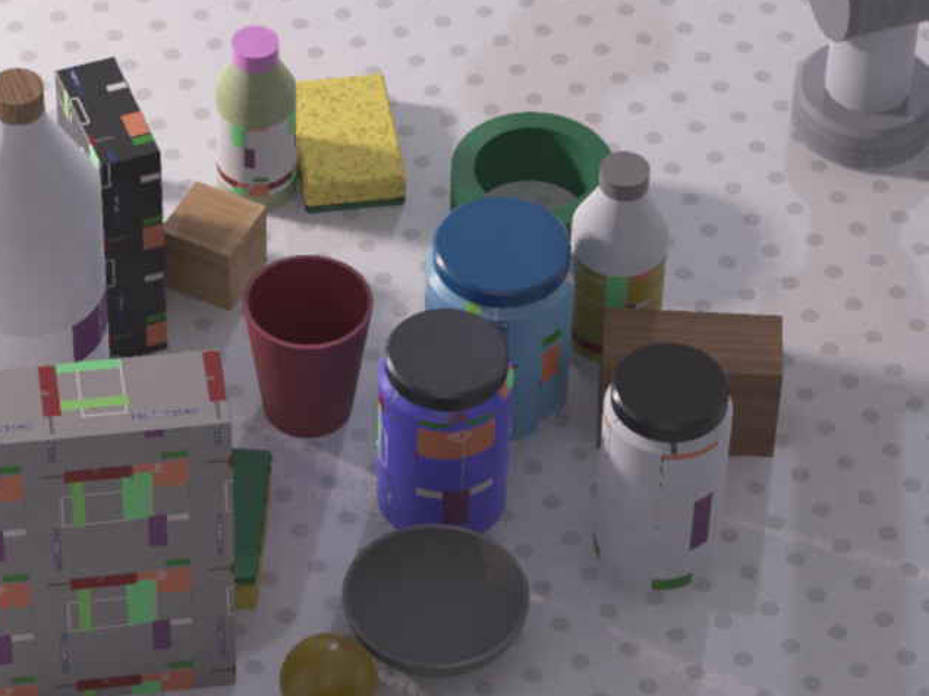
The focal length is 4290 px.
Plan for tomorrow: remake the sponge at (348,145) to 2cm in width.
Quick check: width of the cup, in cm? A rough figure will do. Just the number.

7

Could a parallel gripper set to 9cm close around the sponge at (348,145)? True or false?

True

